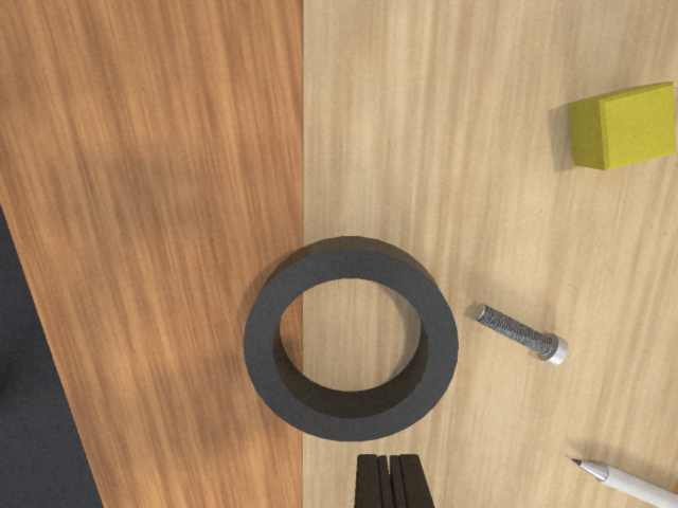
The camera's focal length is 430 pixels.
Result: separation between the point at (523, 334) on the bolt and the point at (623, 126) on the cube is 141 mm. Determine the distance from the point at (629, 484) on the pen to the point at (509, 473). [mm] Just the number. 87
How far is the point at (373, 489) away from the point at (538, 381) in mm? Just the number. 229
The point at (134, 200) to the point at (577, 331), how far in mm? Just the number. 323
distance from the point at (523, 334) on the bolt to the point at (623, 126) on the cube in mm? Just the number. 141
